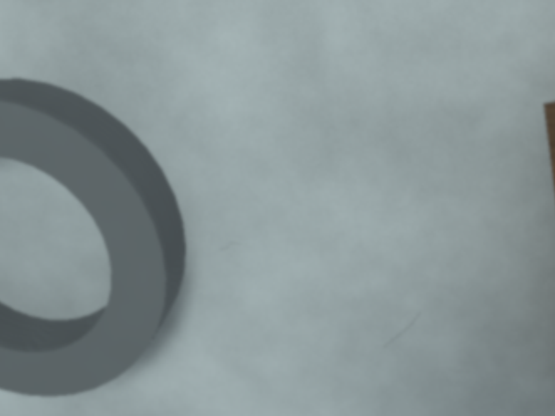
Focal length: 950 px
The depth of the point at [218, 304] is 34.4 centimetres.
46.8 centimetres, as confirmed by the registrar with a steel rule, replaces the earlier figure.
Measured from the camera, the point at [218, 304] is 46.8 centimetres away.
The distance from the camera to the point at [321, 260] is 44.7 centimetres.
